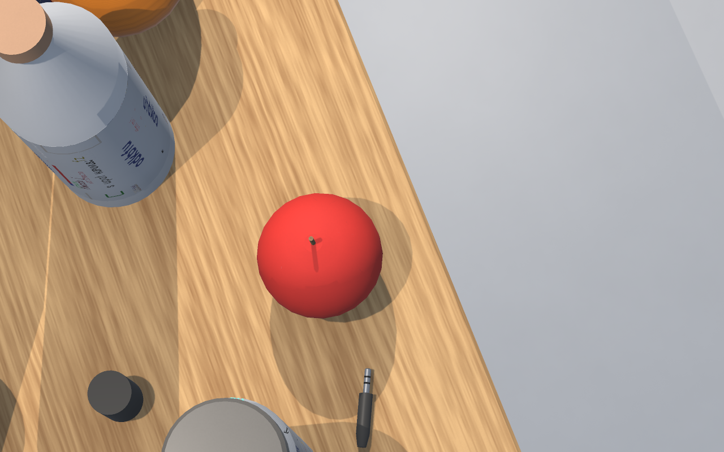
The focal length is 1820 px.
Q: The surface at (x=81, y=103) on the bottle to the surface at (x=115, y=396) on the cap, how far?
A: Roughly 17.9cm
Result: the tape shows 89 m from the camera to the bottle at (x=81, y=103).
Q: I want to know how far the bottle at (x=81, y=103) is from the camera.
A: That 89 m doesn't fit this picture. I'd estimate 88.8cm.
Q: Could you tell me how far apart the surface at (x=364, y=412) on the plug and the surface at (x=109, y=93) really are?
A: Roughly 23cm
